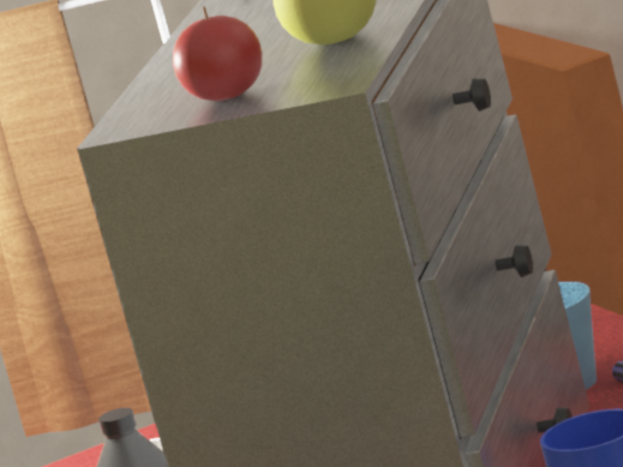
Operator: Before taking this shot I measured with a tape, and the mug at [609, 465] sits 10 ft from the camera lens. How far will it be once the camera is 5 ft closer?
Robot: 5 ft
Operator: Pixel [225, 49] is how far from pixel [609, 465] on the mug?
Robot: approx. 1.5 ft
